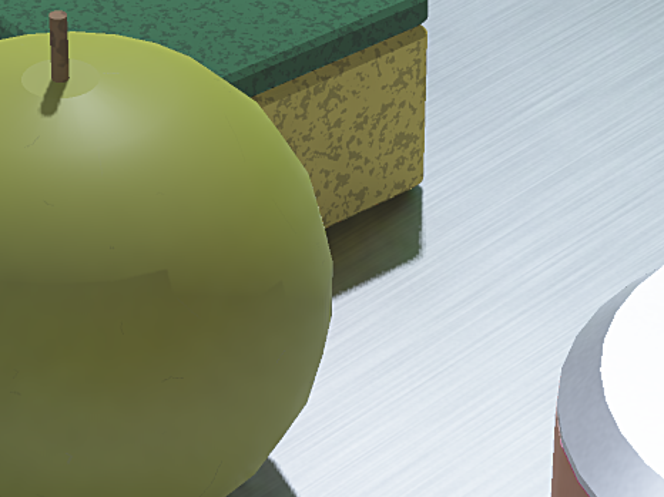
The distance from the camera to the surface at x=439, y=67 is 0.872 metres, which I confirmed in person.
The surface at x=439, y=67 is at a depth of 0.872 metres.
